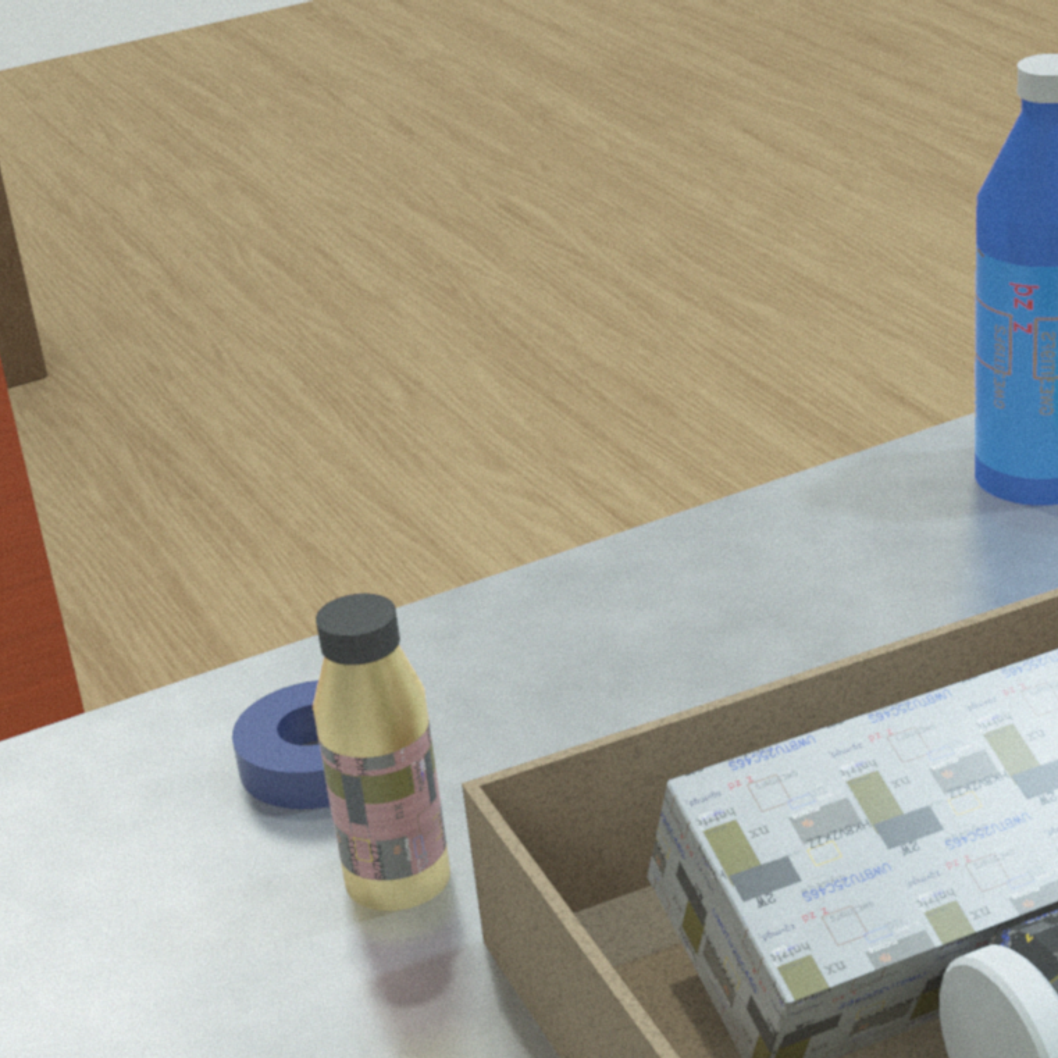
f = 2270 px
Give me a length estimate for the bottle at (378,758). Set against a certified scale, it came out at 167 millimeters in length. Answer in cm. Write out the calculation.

True size = 16.7 cm, as given
So the length is 16.7 cm.
